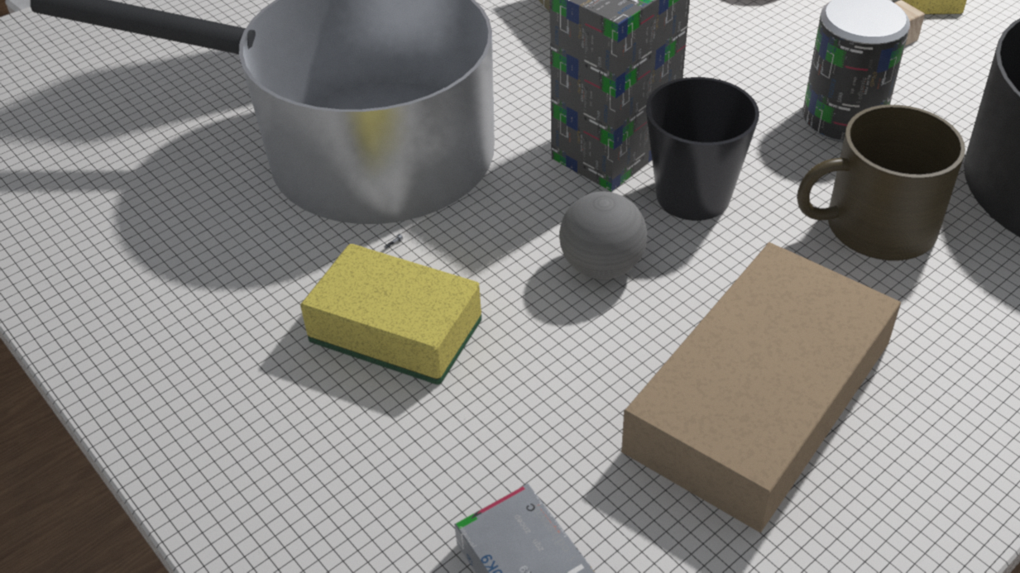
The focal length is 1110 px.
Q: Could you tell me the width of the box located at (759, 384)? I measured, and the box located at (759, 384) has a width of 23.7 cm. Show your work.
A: Real size ≈ 23.7 cm, as given
There's nothing to calculate: the width is 23.7 cm.
